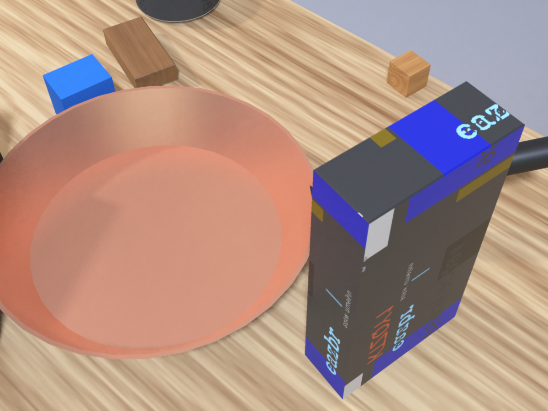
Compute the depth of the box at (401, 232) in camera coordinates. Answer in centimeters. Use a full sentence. Seen from the camera, the box at (401, 232) lies at a depth of 34.8 cm.
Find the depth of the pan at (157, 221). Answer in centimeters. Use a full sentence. The range from the camera to the pan at (157, 221) is 55.4 cm.
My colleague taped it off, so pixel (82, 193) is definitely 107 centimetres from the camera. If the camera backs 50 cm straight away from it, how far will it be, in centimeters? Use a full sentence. That would be 157 cm.
